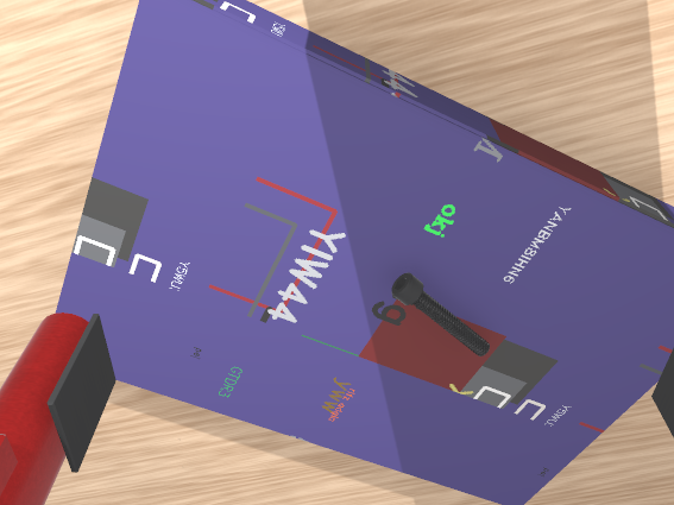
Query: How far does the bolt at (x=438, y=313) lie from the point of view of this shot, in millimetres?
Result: 205 mm.
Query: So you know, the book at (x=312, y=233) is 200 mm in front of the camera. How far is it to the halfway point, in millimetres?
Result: 100 mm.
